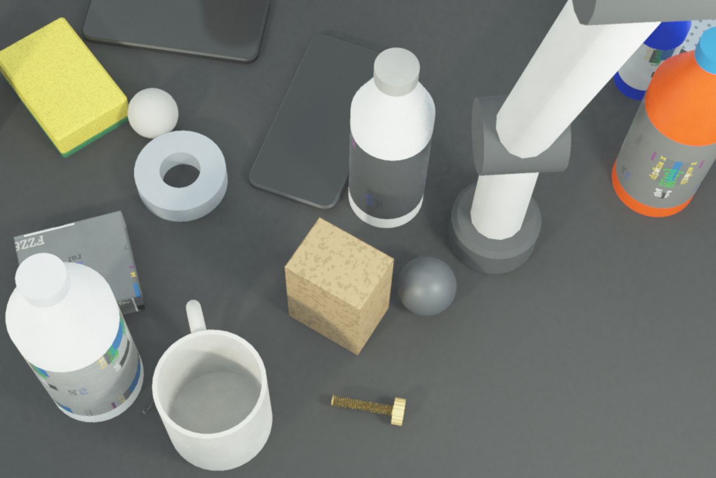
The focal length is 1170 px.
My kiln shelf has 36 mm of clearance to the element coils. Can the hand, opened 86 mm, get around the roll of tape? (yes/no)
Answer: Yes
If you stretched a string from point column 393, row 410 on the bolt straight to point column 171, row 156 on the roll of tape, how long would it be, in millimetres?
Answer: 269 mm
